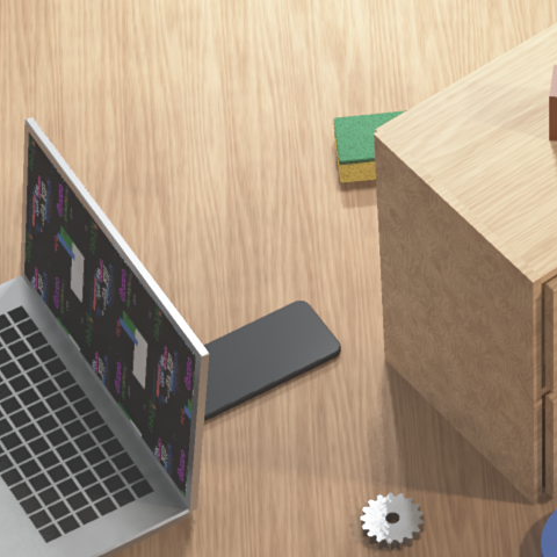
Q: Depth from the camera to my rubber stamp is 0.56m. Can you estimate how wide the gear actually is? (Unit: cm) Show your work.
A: Distance from the camera: about 366.0 cm
Edge pixels: (361, 522), (422, 522)
Size in the image = 422 - 361 = 61 px
Focal length: about 4030 px
True size = distance from the camera * size in the image / focal length = 366.0 * 61 / 4030 = 5.5 cm
